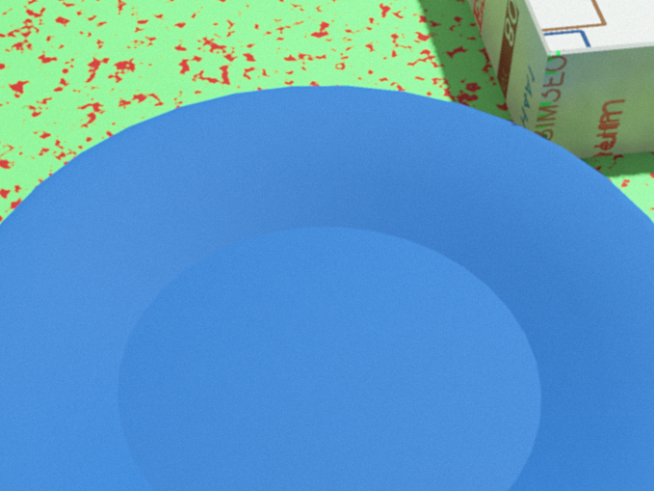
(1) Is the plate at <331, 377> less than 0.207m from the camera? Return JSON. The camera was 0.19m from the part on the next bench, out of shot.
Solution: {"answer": false}
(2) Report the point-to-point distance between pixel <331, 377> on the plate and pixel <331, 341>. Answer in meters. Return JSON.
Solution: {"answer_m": 0.011}
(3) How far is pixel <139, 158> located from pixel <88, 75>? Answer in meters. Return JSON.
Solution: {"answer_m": 0.059}
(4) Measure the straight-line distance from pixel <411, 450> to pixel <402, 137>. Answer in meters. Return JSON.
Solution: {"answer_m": 0.092}
